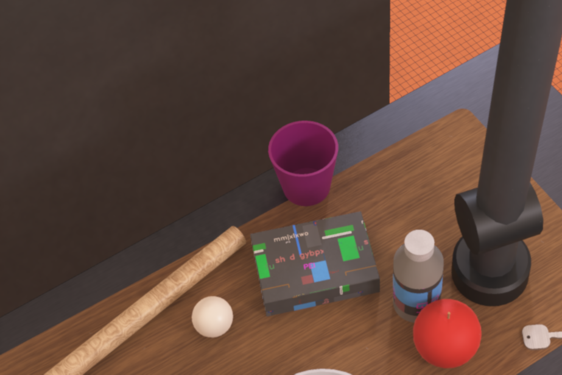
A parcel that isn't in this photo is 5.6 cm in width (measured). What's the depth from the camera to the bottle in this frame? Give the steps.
Real size ≈ 5.0 cm
Edges: (393, 275), (442, 276)
Size in the image = √((442 − 393)² + (276 − 275)²) = 49 px
Focal length ≈ 1150 px
Distance from the camera = focal length × real size ÷ size in the image = 1150 × 5.0 ÷ 49 = 117.3 cm
